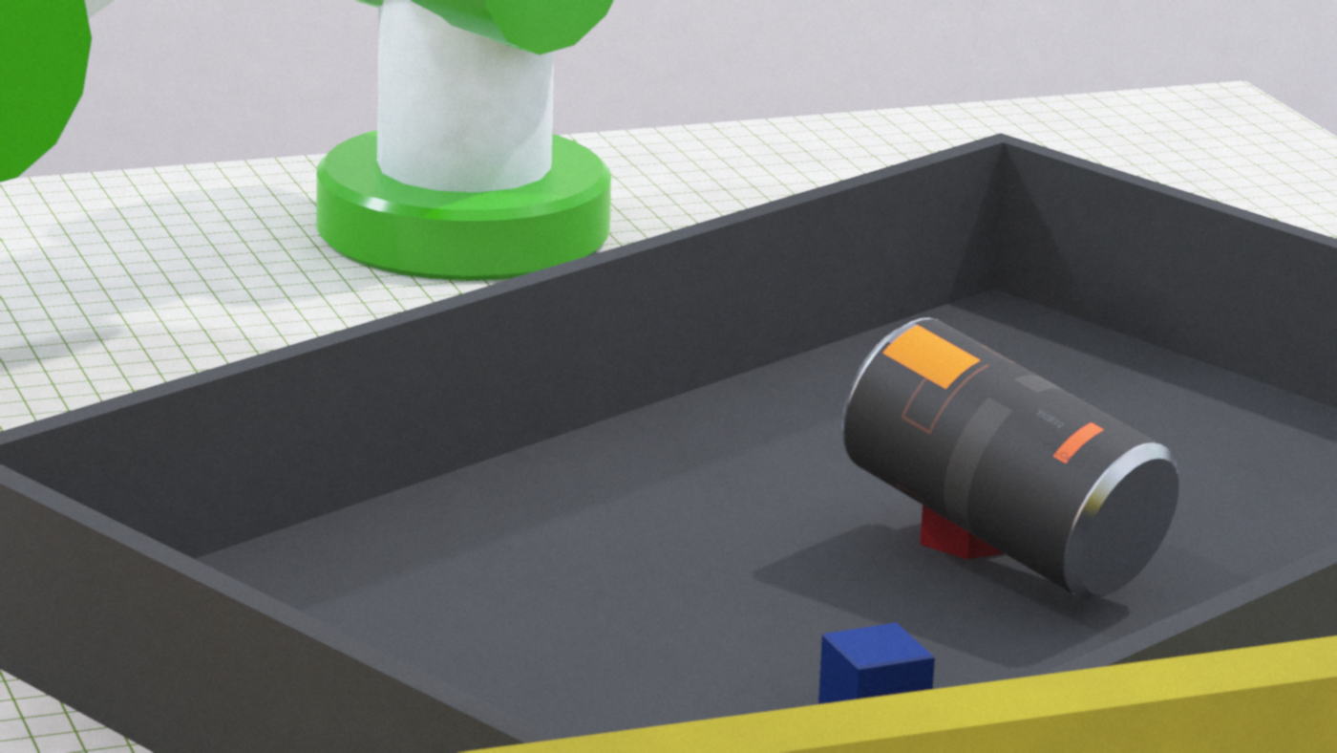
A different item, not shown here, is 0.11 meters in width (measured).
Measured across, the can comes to 0.06 meters.
